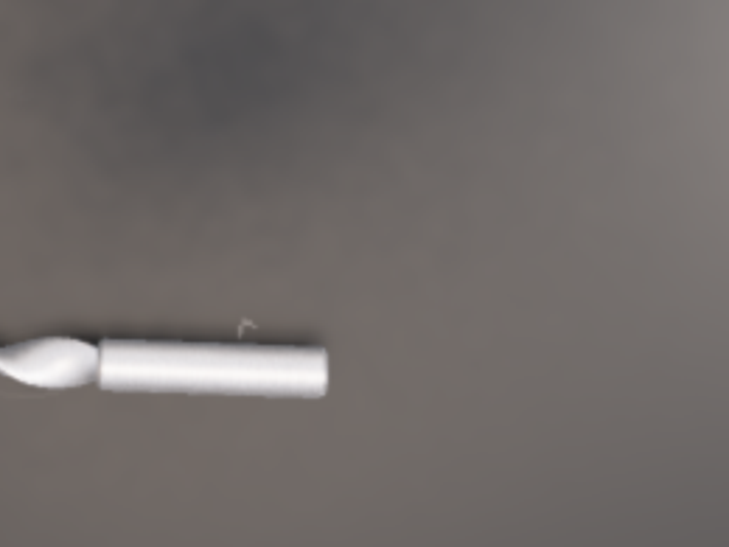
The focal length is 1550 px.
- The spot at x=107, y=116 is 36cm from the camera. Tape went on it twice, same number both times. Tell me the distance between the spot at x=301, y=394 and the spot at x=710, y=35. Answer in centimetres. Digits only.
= 12.5
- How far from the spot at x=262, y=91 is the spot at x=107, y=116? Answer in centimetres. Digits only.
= 3.6
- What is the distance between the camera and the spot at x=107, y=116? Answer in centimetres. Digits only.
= 36
